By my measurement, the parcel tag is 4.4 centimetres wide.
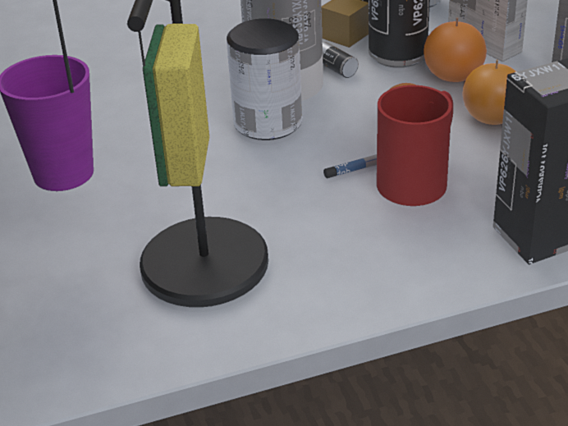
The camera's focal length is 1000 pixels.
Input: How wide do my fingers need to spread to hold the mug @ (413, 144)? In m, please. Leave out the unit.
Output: 0.068
